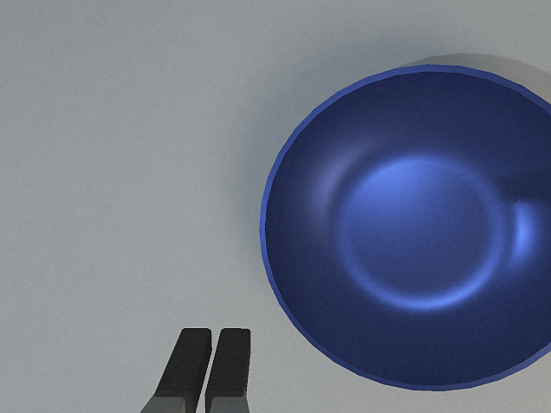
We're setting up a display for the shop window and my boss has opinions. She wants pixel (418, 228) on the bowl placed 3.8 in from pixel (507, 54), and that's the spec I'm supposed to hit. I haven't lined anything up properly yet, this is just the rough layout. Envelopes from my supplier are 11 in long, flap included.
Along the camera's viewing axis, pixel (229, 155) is 9.8 in out.
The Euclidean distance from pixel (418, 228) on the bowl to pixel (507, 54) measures 3.7 in.
